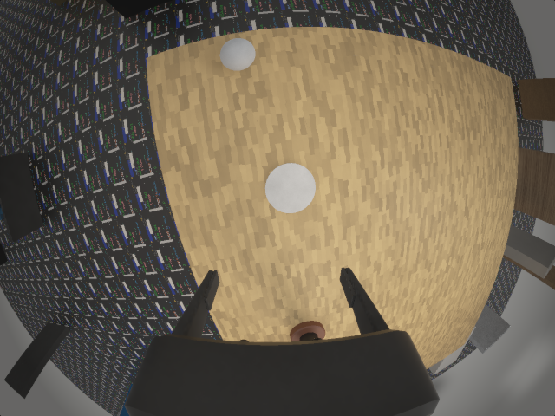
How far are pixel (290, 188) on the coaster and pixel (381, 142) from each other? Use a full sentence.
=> The distance from pixel (290, 188) on the coaster to pixel (381, 142) is 20.4 cm.
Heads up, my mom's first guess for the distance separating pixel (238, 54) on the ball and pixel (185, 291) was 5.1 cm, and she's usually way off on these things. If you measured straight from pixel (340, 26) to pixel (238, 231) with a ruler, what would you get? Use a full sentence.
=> The Euclidean distance from pixel (340, 26) to pixel (238, 231) measures 135.3 cm.
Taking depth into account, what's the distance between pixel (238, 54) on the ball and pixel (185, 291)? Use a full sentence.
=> The segment joining pixel (238, 54) on the ball and pixel (185, 291) has a length of 143.8 cm.
